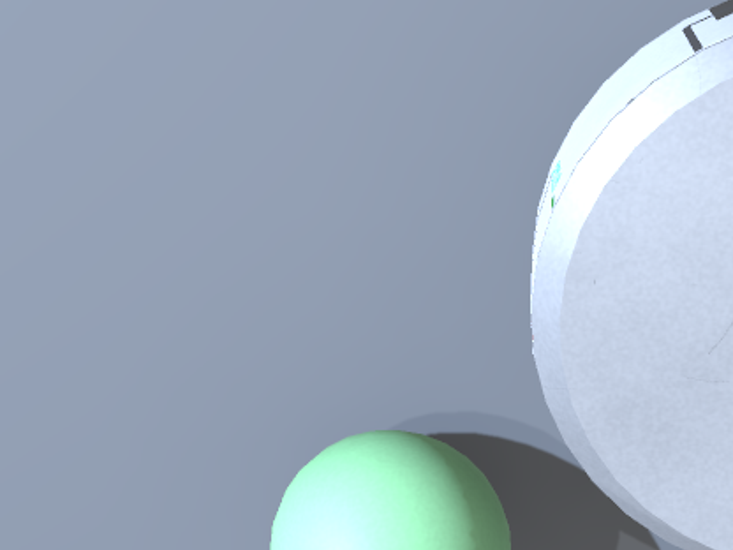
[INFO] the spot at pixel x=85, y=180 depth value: 0.23 m
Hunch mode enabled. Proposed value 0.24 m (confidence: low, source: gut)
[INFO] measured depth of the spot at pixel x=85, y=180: 0.23 m
